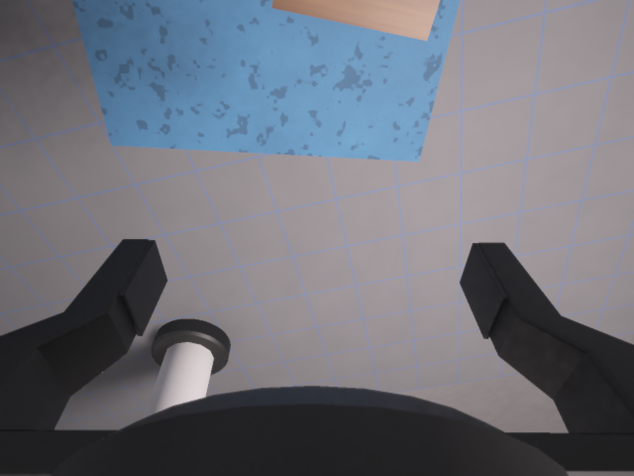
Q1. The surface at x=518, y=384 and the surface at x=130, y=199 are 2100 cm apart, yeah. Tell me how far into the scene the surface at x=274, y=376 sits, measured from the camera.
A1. approximately 508 millimetres

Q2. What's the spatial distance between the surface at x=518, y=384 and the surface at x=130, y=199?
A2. Roughly 2095 millimetres. The 2100 cm figure must have the wrong number or unit.

